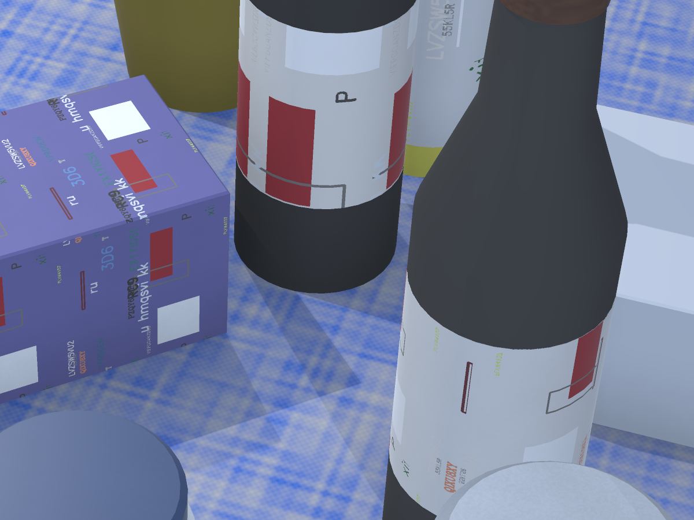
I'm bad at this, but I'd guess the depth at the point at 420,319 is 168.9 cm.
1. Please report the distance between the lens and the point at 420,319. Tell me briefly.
About 61.4 cm.
